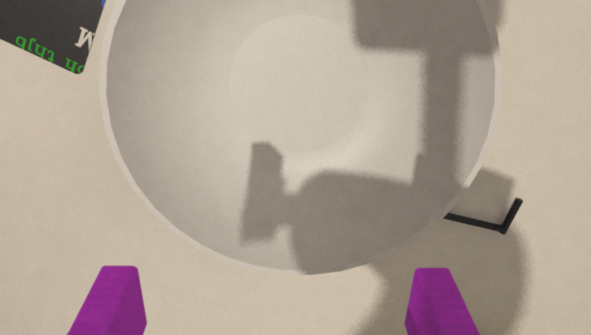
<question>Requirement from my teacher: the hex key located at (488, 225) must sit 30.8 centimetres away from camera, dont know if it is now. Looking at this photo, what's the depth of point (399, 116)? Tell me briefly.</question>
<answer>Maybe 24.1 centimetres.</answer>
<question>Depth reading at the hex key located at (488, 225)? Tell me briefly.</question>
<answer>Roughly 27.6 centimetres from the viewpoint.</answer>
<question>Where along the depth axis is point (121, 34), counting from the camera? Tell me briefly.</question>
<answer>Approximately 19.1 centimetres.</answer>
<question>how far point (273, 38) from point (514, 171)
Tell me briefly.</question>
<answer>15.5 centimetres</answer>
